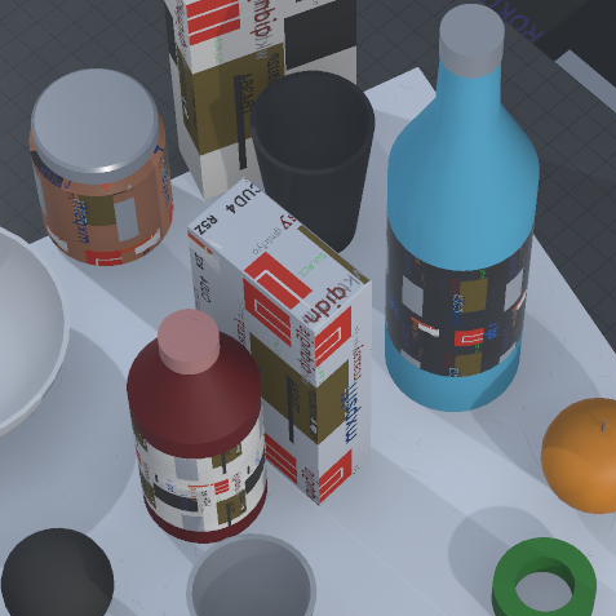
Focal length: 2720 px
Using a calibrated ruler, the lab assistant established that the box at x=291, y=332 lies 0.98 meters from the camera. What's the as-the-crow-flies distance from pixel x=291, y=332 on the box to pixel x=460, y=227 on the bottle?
0.07 meters.
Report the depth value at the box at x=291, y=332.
0.98 meters.
